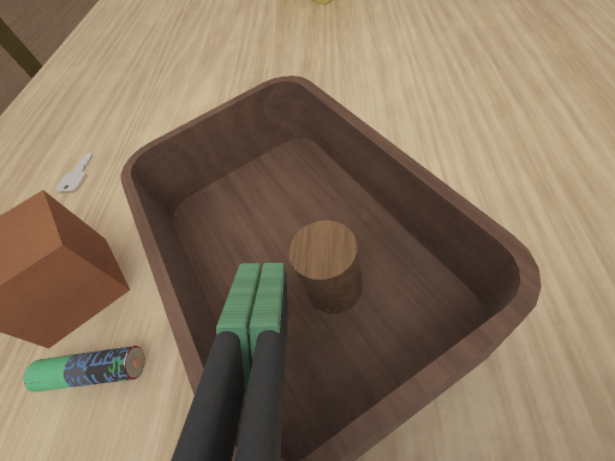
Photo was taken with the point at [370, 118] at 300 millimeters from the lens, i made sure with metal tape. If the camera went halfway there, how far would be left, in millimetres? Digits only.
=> 150
